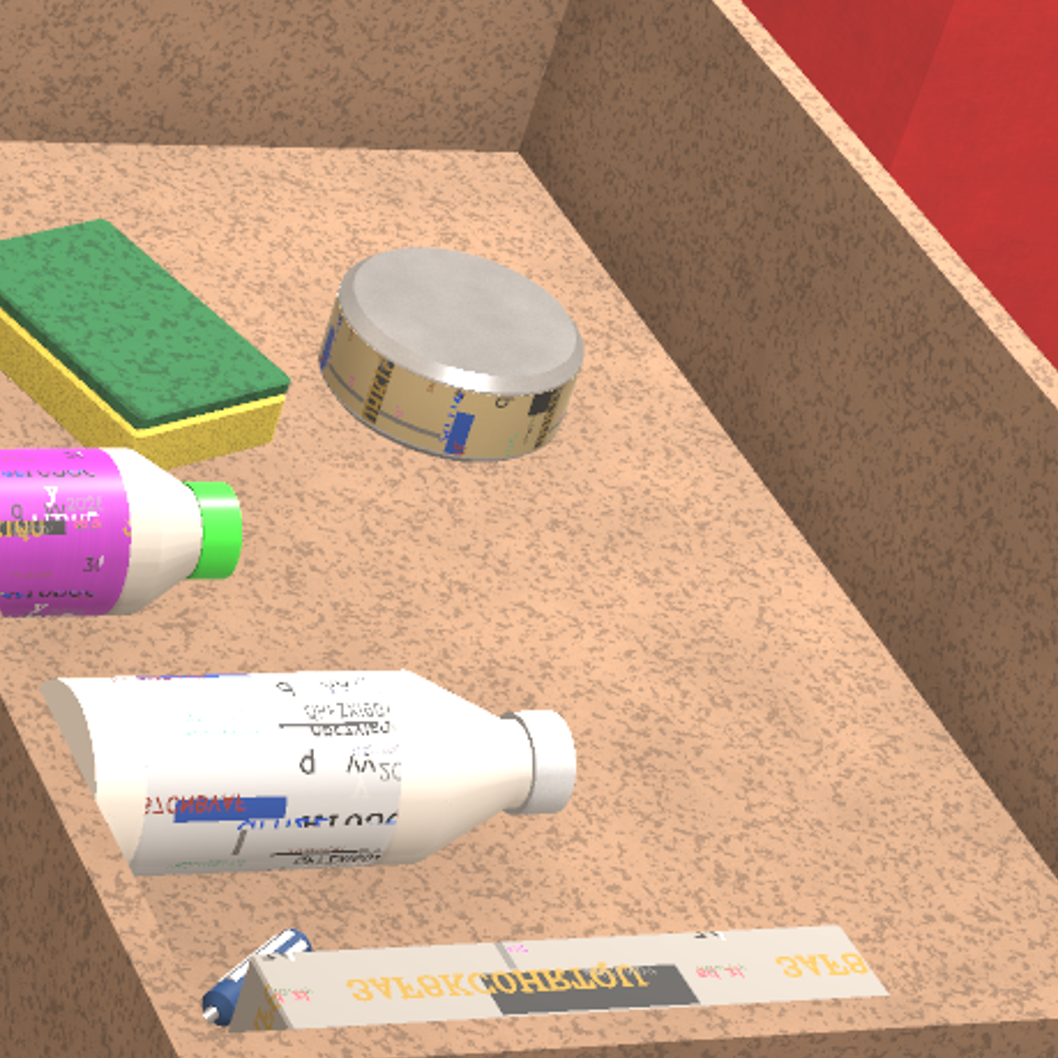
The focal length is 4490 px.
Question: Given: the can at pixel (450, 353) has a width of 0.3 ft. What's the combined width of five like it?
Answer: 1.5 ft

